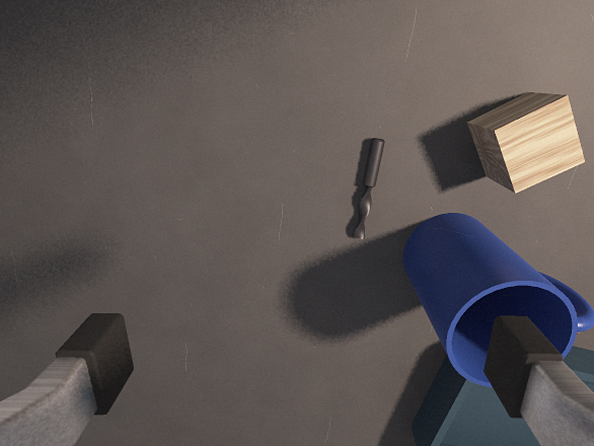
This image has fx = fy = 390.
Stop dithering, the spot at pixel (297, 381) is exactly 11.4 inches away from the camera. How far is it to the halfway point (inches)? 5.7 inches.
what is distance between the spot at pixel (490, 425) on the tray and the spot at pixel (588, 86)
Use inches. 9.7 inches.
